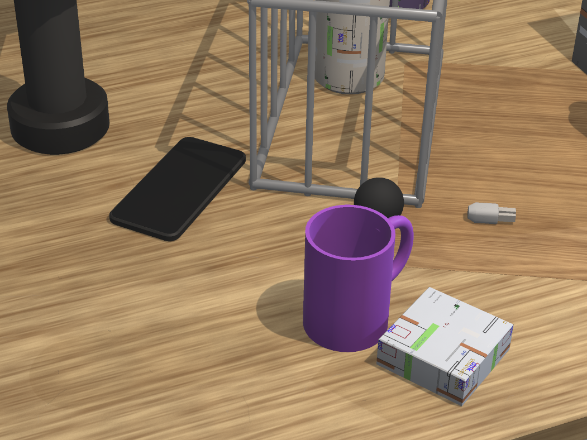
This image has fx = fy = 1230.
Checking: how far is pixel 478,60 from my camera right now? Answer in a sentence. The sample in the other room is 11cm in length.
It's 129.1cm away.
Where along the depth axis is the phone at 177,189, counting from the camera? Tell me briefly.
Approximately 109.1cm.
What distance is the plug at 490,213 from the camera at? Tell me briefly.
Around 106.1cm.
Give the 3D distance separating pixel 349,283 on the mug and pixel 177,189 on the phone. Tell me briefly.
25cm
